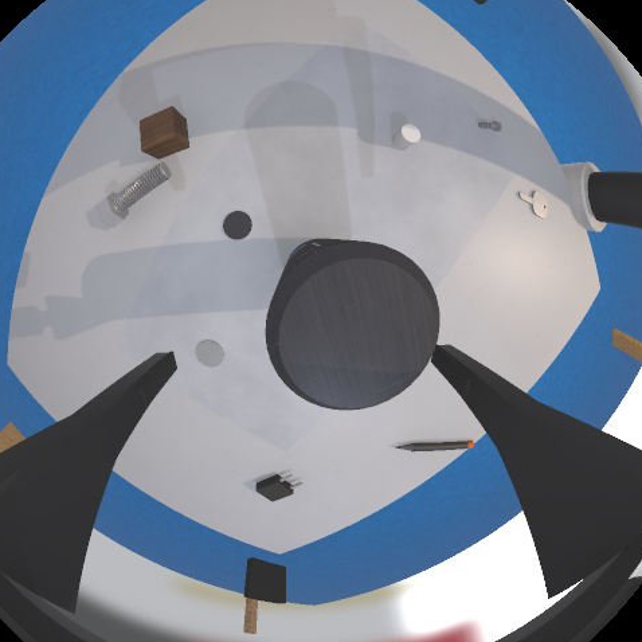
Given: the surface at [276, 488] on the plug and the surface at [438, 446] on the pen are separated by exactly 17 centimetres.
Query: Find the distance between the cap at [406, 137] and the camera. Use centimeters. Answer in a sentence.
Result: The distance between the lens and the cap at [406, 137] is 12.9 centimetres.
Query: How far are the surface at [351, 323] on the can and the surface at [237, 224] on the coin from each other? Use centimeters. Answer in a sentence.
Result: The 3D distance between the surface at [351, 323] on the can and the surface at [237, 224] on the coin comes to 12.9 centimetres.
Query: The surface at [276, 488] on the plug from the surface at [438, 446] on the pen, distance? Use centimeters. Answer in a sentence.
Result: Between the surface at [276, 488] on the plug and the surface at [438, 446] on the pen, the distance is 17 centimetres.
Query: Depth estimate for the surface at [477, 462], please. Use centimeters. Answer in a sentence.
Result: Along the camera's viewing axis, the surface at [477, 462] is 137.9 centimetres out.
